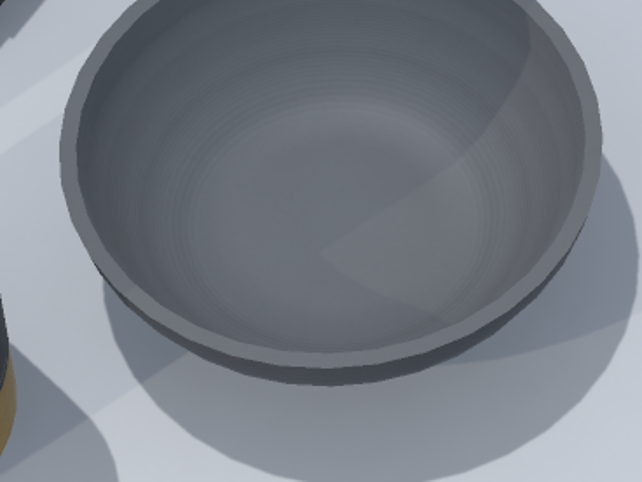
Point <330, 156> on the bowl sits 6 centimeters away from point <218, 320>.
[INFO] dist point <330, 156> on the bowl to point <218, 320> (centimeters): 6
